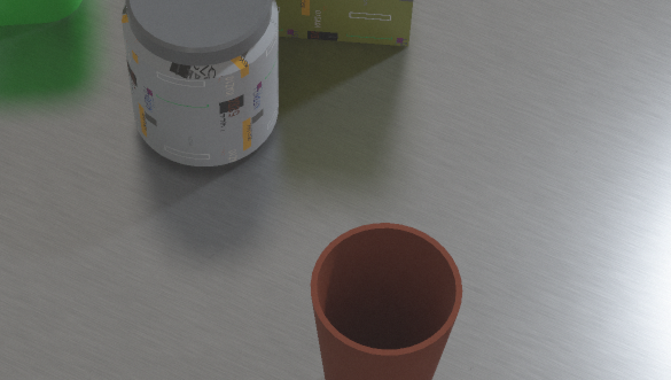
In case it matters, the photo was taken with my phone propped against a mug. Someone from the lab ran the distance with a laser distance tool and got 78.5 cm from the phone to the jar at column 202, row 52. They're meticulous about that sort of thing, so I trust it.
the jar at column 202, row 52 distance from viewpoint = 78.5 cm
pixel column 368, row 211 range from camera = 85.4 cm
